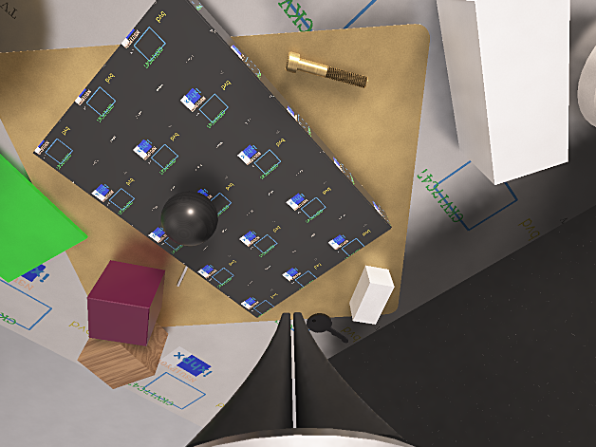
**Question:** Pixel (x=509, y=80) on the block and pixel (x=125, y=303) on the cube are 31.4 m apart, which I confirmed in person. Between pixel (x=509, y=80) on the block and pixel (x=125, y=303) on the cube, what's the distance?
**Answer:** It looks closer to 31.4 cm, so I'd double-check that 31.4 m.

